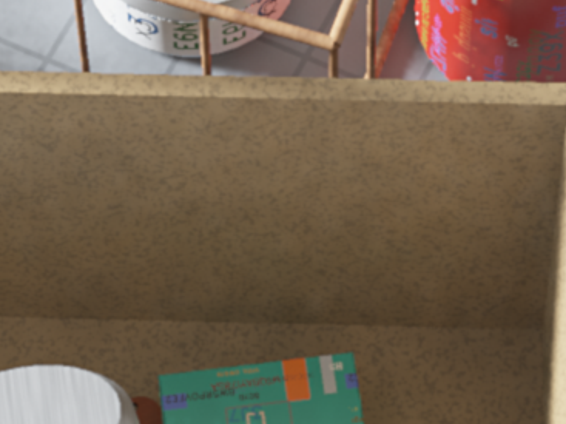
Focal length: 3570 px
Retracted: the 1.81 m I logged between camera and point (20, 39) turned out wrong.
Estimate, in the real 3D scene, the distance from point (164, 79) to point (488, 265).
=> about 0.16 m
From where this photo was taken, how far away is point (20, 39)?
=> about 1.43 m
